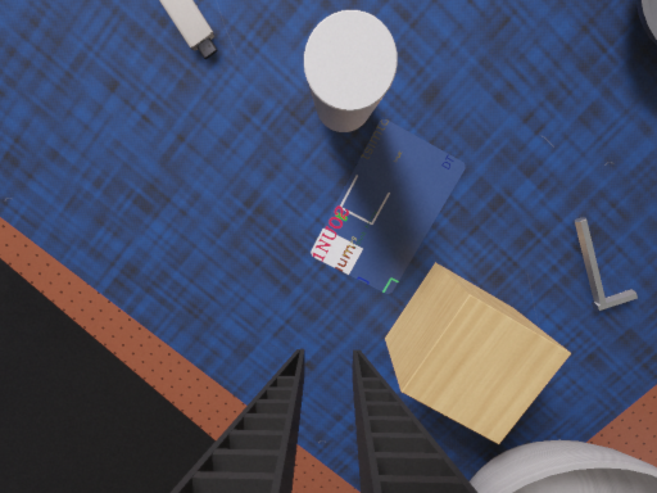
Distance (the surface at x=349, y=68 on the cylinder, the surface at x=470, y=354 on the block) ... 0.13 metres.
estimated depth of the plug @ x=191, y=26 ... 0.184 metres.
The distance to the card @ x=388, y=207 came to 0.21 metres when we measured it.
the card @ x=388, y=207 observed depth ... 0.21 metres.
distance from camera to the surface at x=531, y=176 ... 0.206 metres.
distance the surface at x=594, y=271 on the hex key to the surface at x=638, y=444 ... 0.133 metres.
